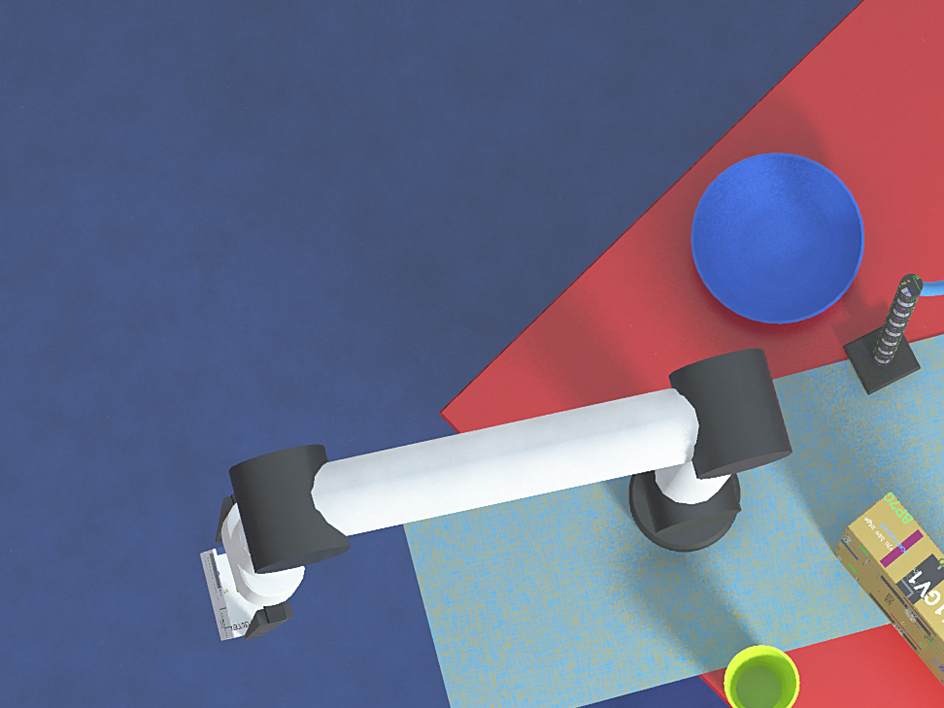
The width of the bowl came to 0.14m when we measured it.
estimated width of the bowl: 0.14m
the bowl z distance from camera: 3.05m
